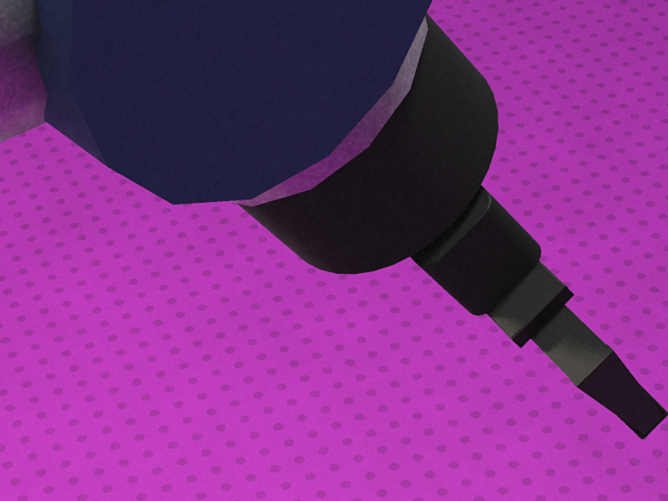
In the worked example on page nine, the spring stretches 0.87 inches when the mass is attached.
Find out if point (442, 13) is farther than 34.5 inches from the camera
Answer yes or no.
Yes.

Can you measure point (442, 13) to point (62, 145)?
12.6 inches.

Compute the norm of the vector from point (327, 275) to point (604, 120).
9.9 inches.

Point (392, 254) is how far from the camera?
17.8 inches.

